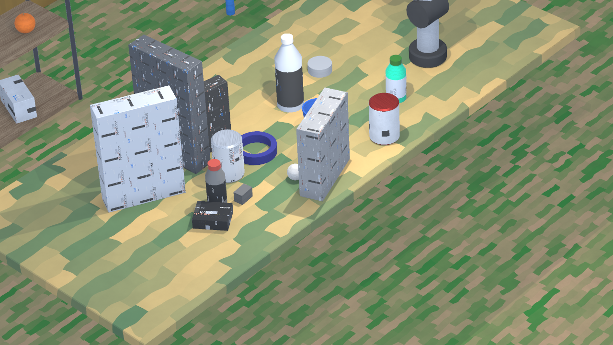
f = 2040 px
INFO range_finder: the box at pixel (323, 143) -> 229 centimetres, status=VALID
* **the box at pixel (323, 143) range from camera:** 229 centimetres
